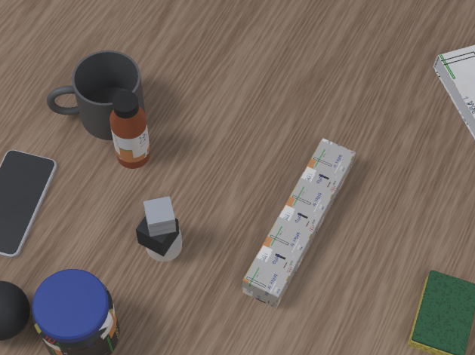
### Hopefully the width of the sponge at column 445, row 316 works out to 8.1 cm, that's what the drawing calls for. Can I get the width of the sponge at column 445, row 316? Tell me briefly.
6 cm

